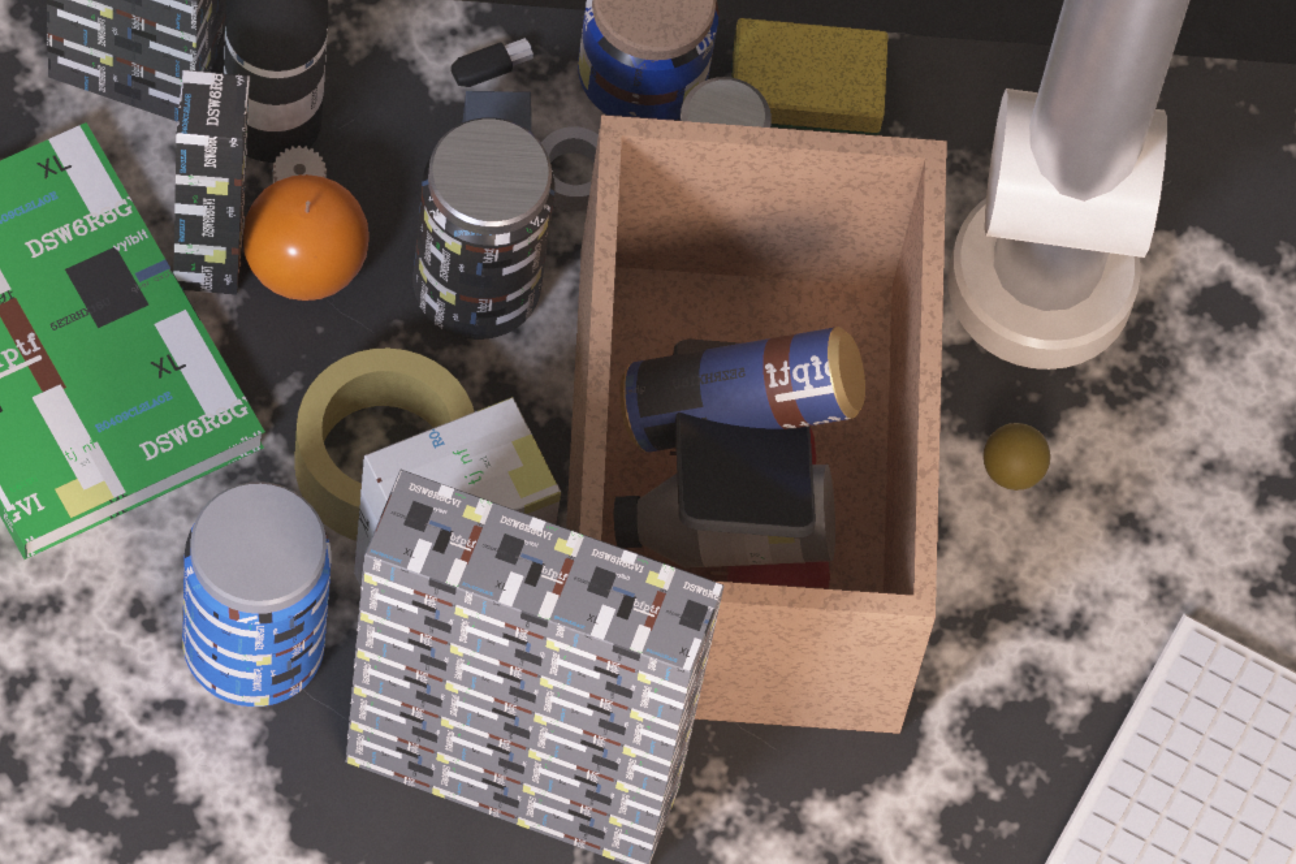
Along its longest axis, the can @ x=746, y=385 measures 0.14 metres.
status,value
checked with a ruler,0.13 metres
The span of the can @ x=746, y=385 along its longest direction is 0.13 metres.
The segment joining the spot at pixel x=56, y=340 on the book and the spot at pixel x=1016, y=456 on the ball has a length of 0.53 metres.
